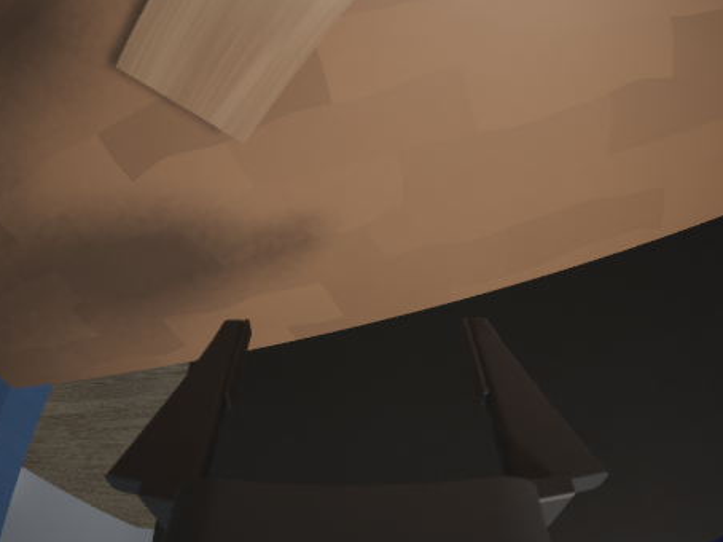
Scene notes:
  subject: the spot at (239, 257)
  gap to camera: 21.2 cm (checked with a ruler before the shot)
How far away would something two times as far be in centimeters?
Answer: 42.4 cm.
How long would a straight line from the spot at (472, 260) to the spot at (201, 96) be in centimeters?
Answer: ~15.1 cm.
